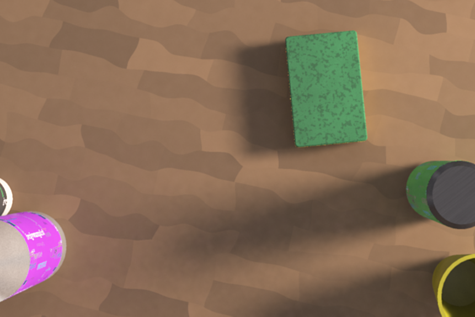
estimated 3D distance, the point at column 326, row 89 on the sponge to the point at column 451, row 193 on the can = 0.167 m
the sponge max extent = 0.1 m
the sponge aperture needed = 0.065 m
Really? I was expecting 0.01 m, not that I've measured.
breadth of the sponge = 0.065 m
